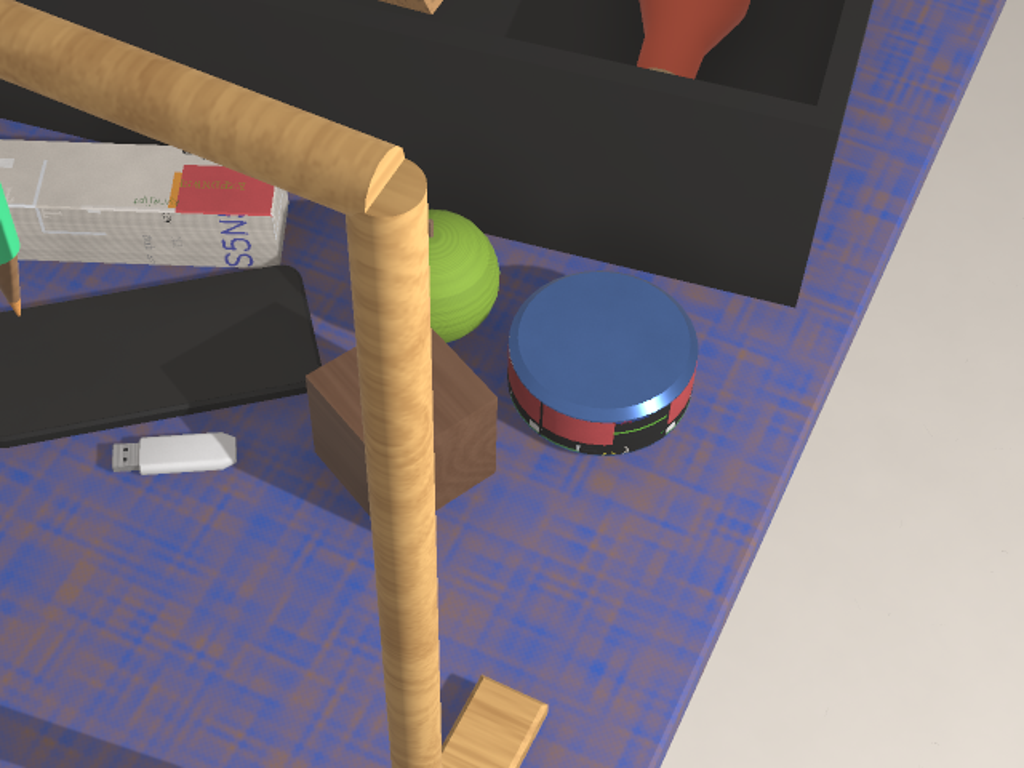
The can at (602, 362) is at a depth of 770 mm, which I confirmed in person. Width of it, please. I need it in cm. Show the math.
Depth ≈ 77.0 cm (your figure)
Opposite edges: (508, 363), (696, 363)
Span in the image = 696 − 508 = 188 px
Focal length ≈ 1740 px
Actual span = depth × span in the image / focal length = 77.0 × 188 / 1740 = 8.3 cm
